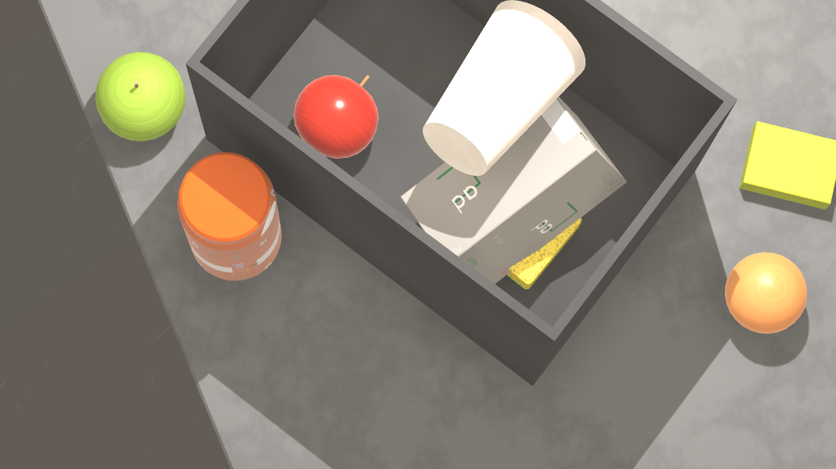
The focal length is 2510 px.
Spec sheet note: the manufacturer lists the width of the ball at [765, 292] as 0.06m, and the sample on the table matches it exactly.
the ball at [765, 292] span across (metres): 0.06
